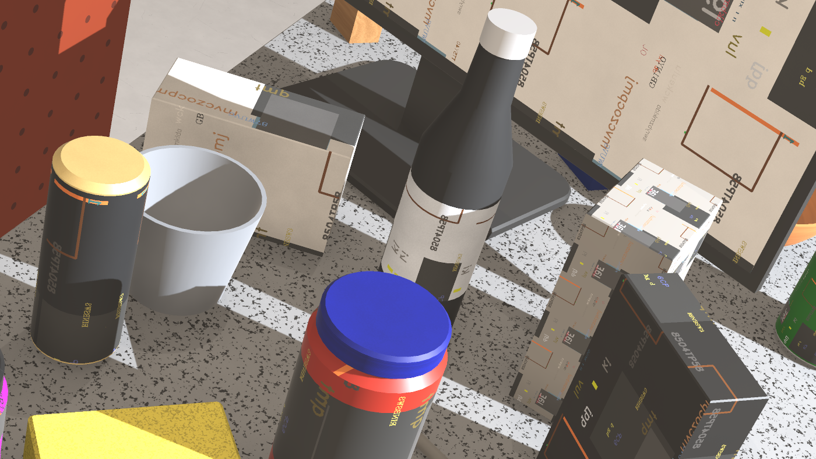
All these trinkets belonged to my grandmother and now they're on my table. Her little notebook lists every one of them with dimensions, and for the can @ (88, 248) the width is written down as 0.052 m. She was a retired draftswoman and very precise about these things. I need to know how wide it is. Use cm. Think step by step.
Actual size = 5.2 cm (your figure)
Answer: 5.2 cm
